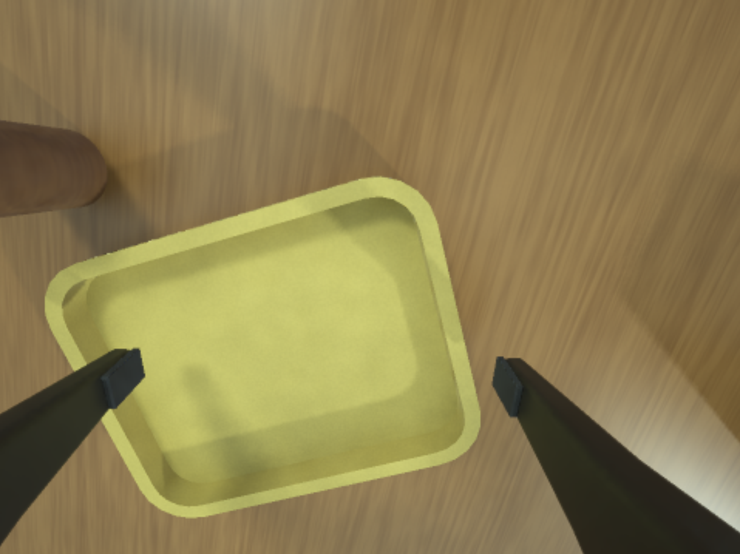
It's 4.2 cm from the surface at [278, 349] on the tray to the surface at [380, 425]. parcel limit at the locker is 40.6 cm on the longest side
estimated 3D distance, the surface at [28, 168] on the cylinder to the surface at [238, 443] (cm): 9.6
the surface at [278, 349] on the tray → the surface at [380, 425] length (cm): 4.2
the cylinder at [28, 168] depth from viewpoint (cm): 7.6
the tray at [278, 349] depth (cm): 11.4
